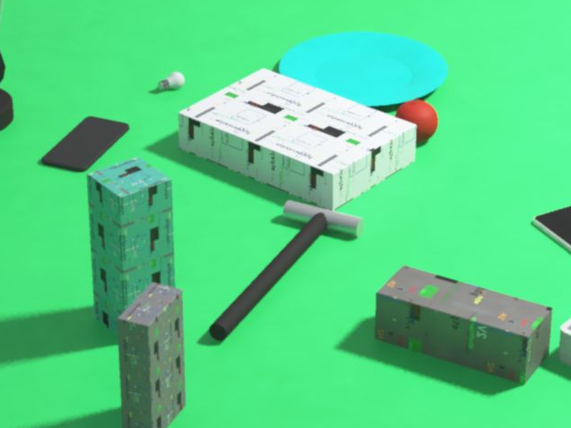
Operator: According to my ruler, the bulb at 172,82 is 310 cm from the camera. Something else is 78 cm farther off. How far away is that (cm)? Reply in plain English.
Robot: That comes to 388 cm.
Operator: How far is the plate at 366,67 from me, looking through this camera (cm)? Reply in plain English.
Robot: That's 317 cm.
